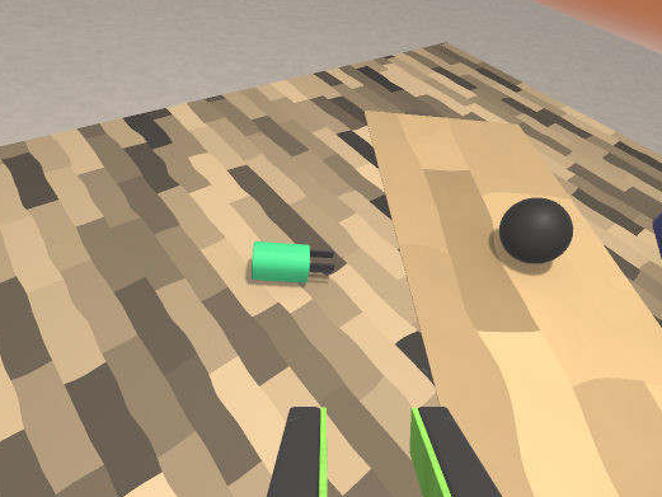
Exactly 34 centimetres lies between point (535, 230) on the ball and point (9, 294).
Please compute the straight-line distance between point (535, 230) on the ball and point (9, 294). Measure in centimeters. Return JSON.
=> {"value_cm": 34}
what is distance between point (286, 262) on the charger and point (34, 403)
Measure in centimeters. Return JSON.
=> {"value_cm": 14.9}
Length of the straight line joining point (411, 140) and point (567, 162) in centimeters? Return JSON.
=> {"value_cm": 17.1}
